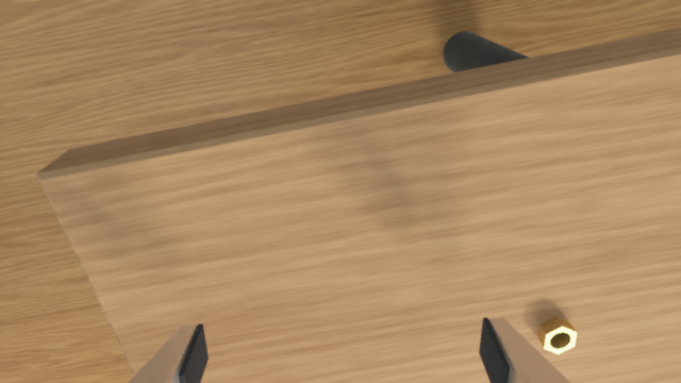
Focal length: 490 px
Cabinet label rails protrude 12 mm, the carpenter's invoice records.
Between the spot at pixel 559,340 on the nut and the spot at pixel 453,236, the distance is 71 mm.
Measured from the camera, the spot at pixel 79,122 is 1120 mm away.
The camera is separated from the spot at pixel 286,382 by 218 mm.
